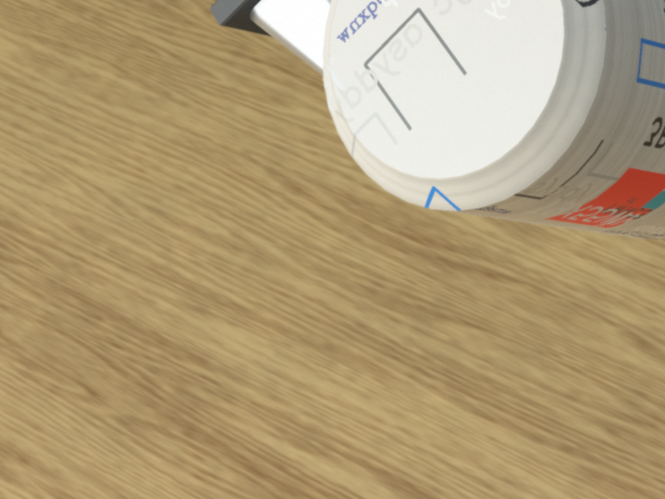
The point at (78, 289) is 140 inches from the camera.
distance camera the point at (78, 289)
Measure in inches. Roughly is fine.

140 inches

